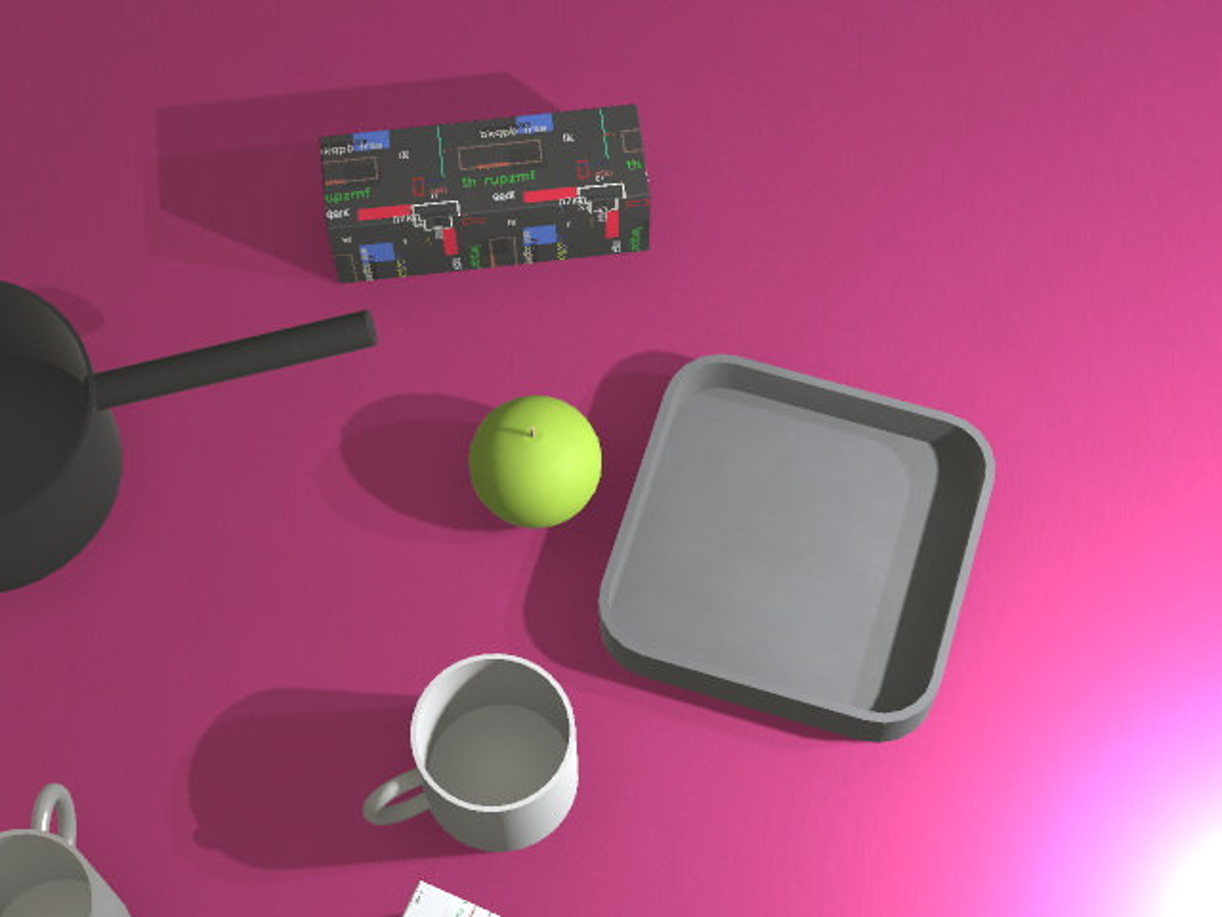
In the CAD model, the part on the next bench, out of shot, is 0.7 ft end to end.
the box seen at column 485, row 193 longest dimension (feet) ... 0.7
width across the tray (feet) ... 0.7
